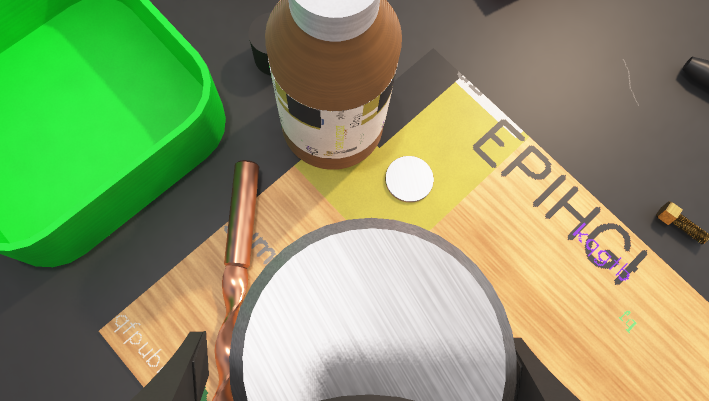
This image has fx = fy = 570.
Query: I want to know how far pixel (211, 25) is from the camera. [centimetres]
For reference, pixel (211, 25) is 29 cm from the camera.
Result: 29 cm
